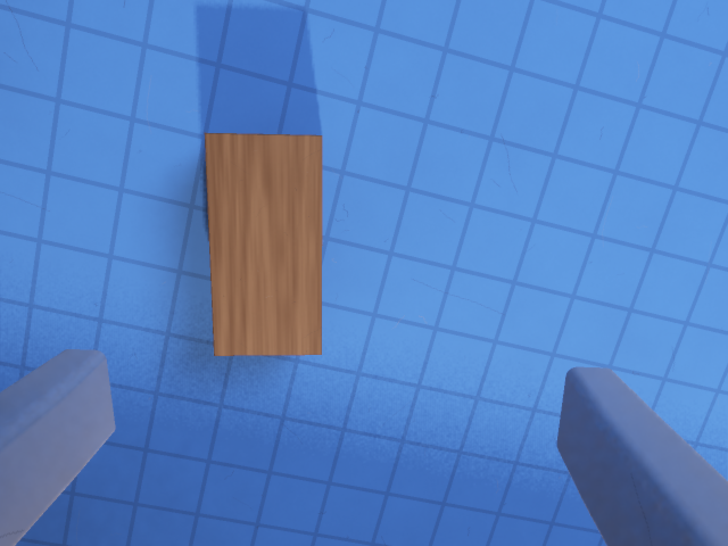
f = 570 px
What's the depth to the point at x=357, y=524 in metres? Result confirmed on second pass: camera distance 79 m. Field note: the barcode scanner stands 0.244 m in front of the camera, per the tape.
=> I think there's been a mix-up: it looks like 0.377 m, not 79 m.
